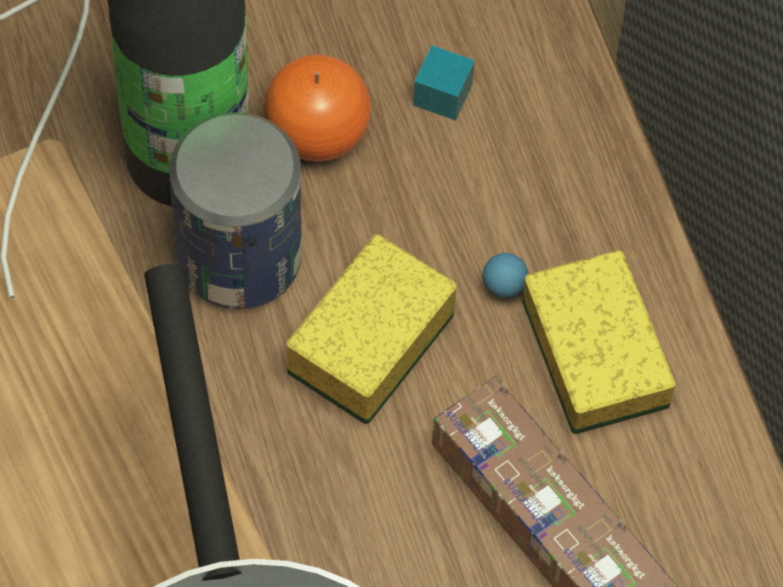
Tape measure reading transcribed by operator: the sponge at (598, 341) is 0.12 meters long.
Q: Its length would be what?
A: 0.12 meters
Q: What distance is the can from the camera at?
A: 2.03 meters
